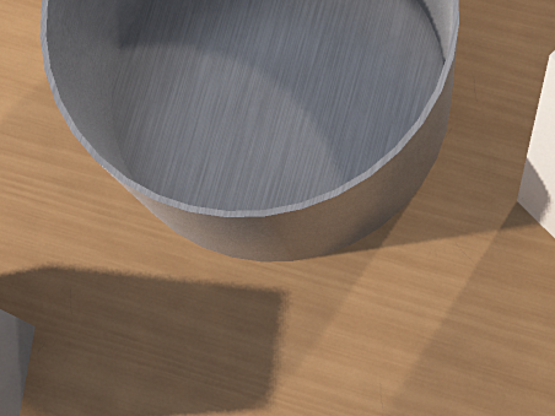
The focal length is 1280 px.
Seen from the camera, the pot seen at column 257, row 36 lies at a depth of 72.6 cm.
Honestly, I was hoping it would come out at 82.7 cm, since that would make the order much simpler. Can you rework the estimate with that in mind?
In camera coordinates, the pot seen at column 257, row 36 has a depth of 72.6 cm.
